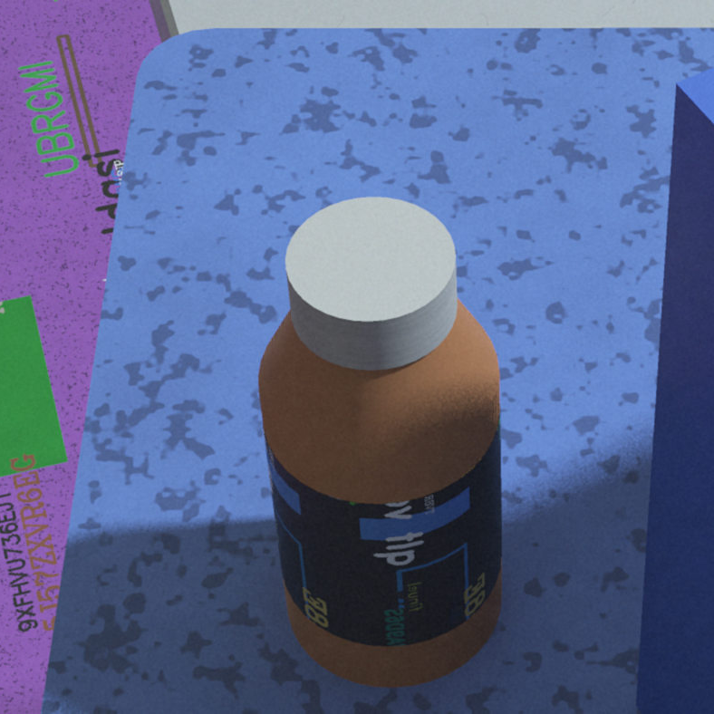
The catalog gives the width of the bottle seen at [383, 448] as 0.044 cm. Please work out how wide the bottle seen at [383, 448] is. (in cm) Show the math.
0.044 cm can't be right, so I'll go by the picture.
Depth ≈ 44.9 cm
Opposite edges: (265, 447), (500, 437)
Apparent size = √((500 − 265)² + (447 − 437)²) = 235 px
Focal length ≈ 2410 px
True size = depth × apparent size / focal length = 44.9 × 235 / 2410 = 4.4 cm
